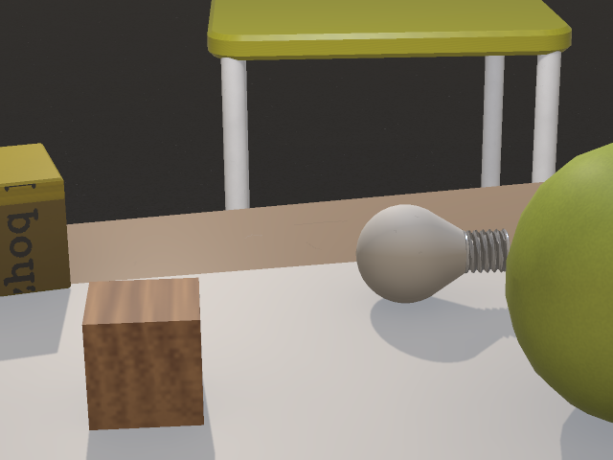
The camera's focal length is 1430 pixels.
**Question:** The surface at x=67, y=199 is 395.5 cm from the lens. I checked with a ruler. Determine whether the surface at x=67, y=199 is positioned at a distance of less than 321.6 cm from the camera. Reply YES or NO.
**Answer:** NO

